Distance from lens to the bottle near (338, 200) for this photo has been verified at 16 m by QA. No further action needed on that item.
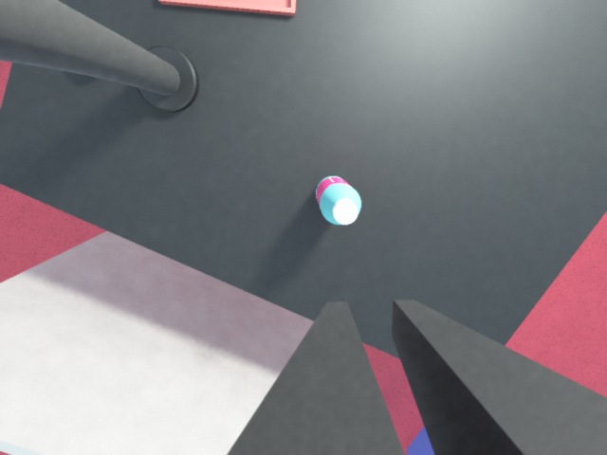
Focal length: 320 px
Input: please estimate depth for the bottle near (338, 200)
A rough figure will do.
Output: About 16 in, going by the photo. Is 16 m a typo?
